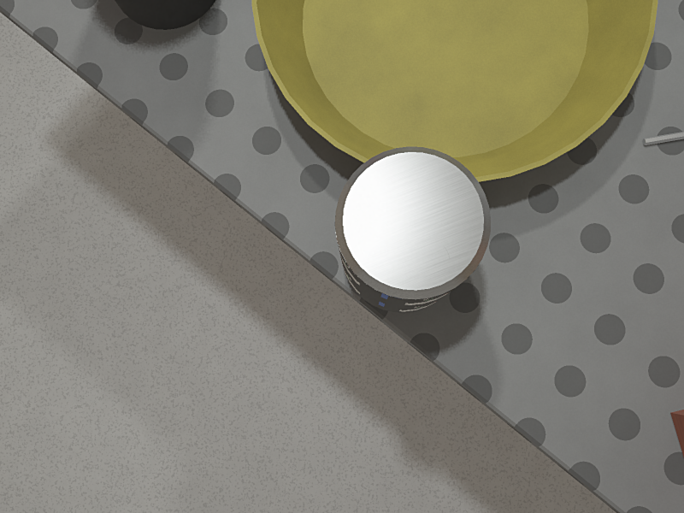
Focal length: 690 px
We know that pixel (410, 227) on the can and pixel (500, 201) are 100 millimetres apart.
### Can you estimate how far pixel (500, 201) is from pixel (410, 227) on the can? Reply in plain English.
It comes to 100 millimetres.

